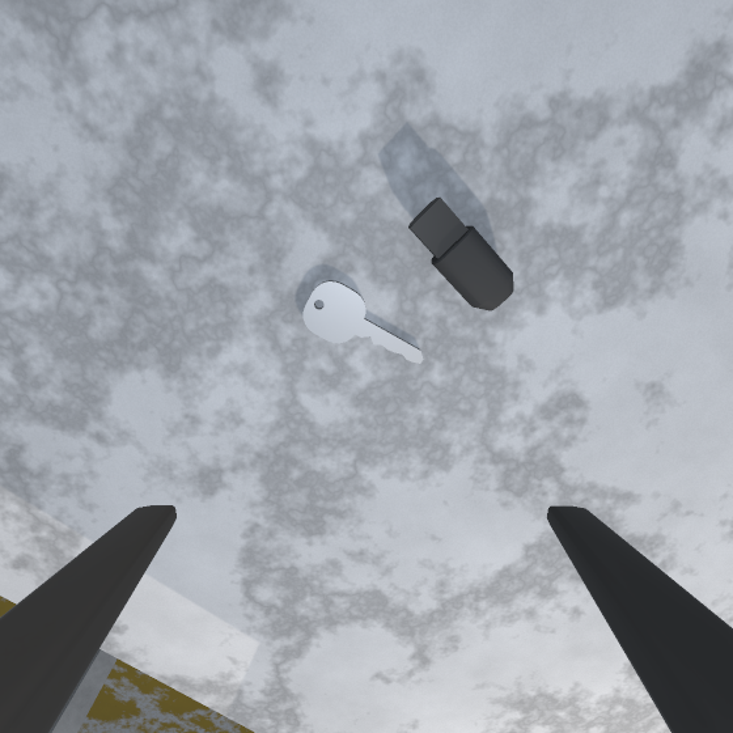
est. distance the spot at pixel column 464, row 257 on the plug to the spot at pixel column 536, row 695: 277mm
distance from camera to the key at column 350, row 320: 174mm
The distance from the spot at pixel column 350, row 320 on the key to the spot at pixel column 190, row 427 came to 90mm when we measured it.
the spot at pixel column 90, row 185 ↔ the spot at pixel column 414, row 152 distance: 122mm
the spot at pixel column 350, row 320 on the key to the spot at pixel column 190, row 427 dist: 90mm
